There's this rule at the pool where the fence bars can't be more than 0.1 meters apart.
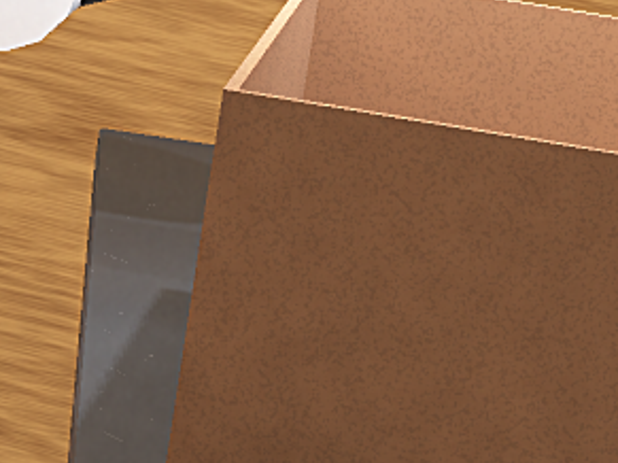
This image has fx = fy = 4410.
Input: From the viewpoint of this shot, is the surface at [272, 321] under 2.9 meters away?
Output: yes
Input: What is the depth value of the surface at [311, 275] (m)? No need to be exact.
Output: 2.1 meters
